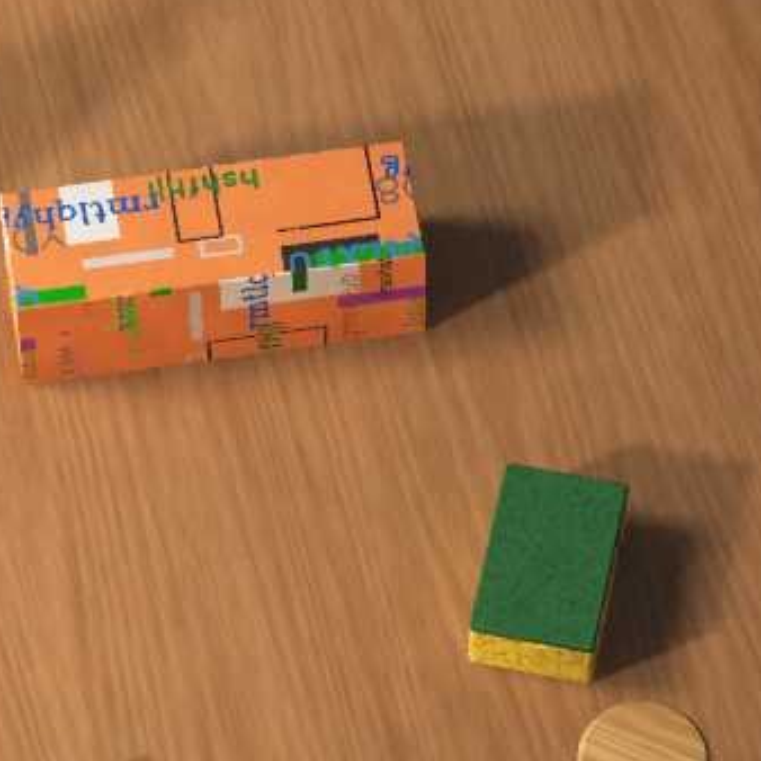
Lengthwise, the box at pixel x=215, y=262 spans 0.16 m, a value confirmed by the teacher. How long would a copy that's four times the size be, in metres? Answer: 0.64 metres
